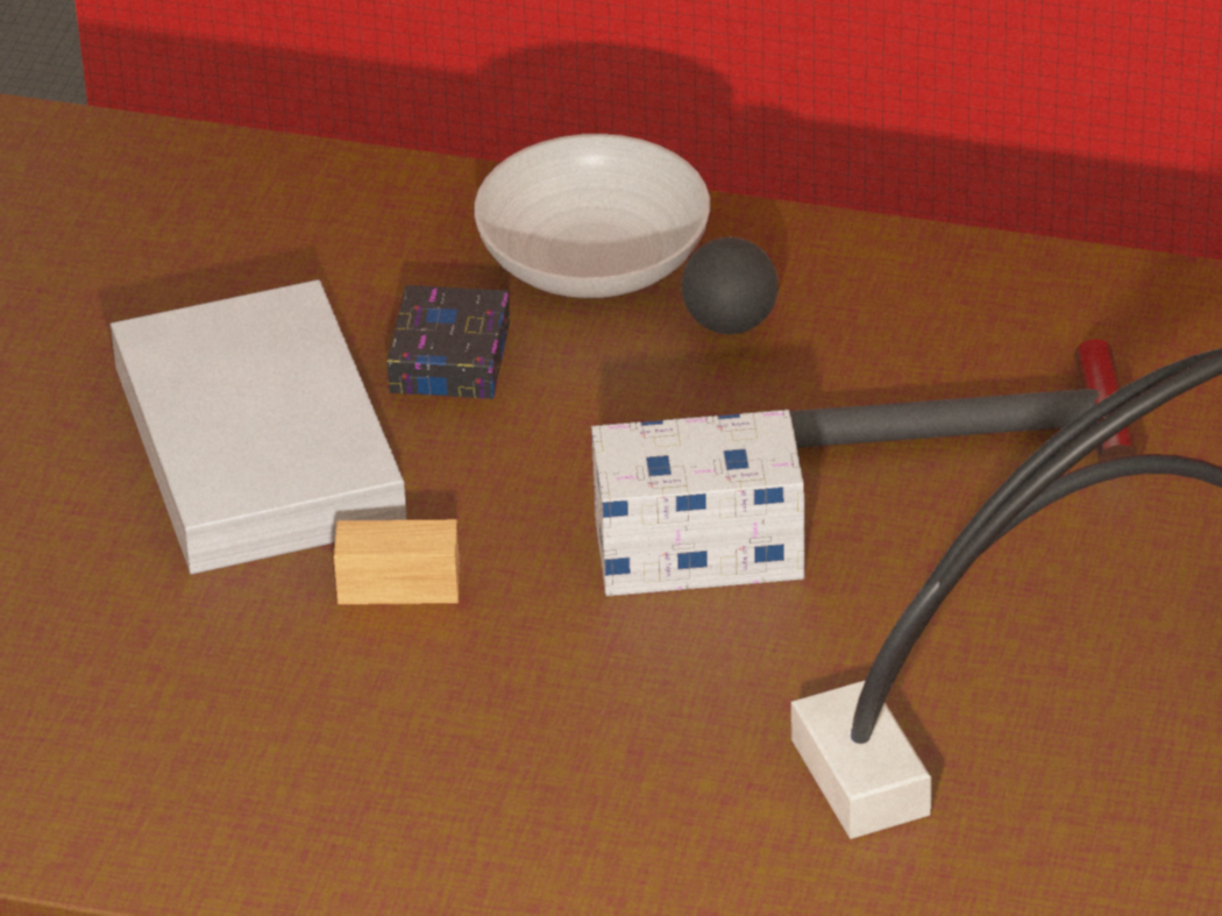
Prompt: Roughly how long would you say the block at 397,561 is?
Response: 0.08 m

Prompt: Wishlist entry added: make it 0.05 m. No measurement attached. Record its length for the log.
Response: 0.08 m

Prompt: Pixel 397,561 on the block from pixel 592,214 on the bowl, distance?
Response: 0.42 m

